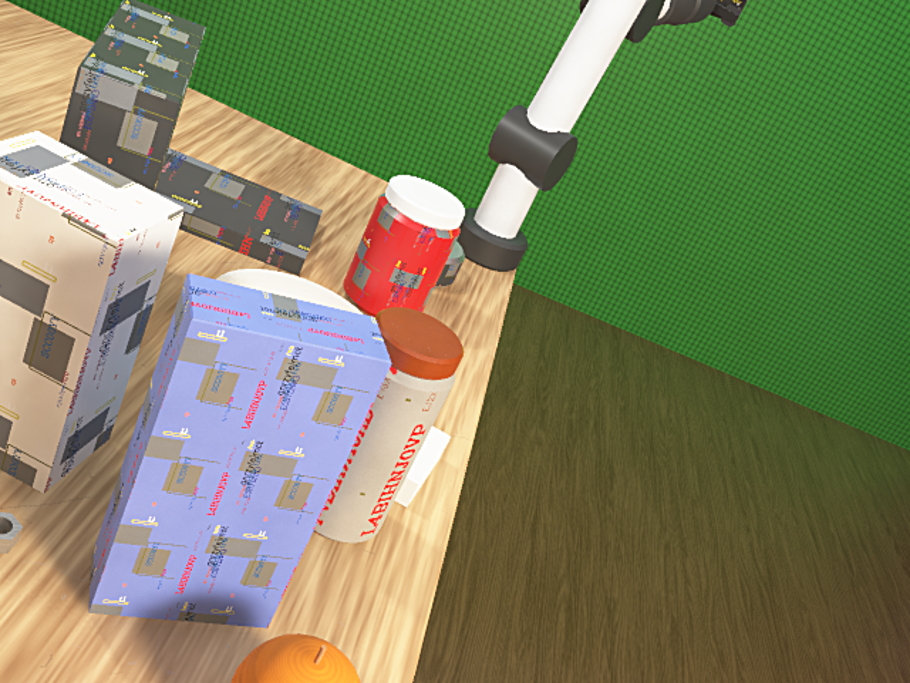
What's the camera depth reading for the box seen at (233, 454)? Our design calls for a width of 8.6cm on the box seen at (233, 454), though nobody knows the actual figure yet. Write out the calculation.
True size ~ 9.7 cm
Edge pixels: (134, 432), (327, 497)
Size in pixels = sqrt((327 - 134)**2 + (497 - 432)**2) = 204 px
Focal length ~ 1000 px
Depth = focal length * true size / size in pixels = 1000 * 9.7 / 204 = 47.5 cm
